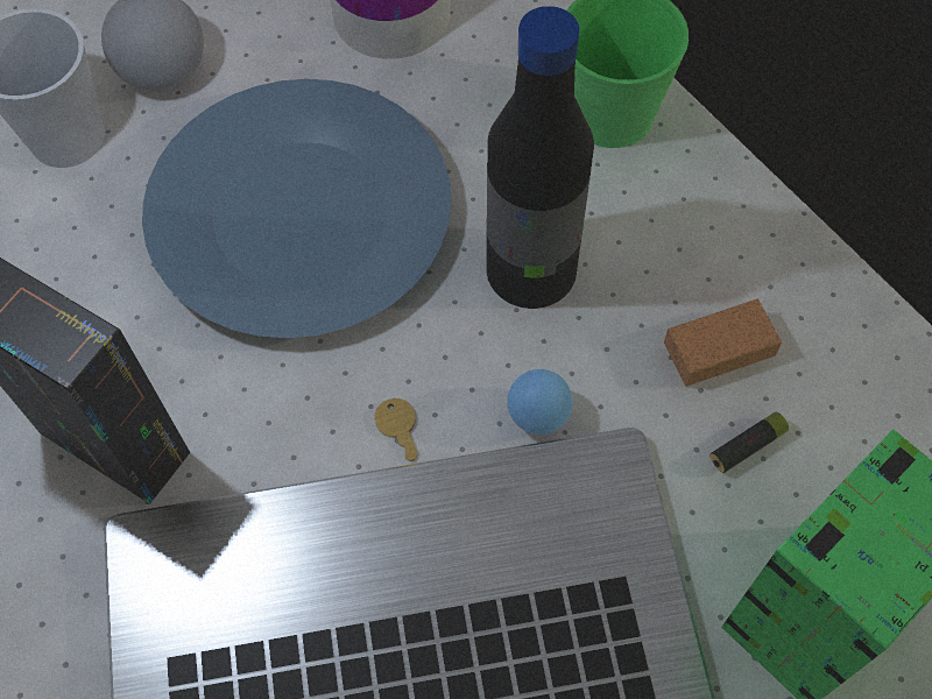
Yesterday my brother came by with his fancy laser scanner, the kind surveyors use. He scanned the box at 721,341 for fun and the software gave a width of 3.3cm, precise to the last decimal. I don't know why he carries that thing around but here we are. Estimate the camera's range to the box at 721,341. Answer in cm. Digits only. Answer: 66.4
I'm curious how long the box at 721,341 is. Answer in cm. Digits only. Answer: 5.8
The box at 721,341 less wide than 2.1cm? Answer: Nope.
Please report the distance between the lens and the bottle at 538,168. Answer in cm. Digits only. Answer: 57.9
